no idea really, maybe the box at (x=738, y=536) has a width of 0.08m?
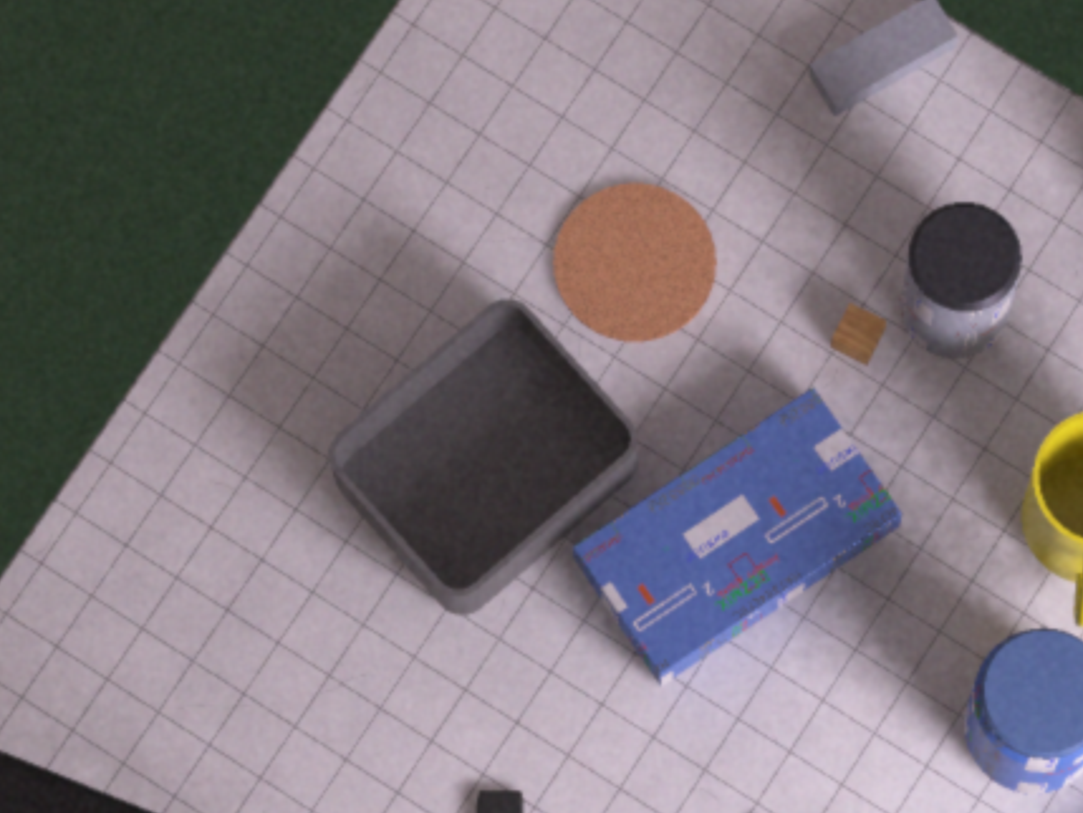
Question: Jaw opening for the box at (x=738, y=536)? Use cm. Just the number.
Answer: 10

